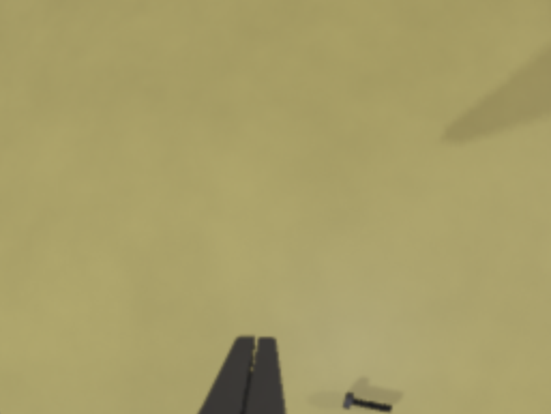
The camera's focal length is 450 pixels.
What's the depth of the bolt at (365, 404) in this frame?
18 centimeters.
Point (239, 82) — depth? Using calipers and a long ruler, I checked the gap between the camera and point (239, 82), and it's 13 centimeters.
13 centimeters.
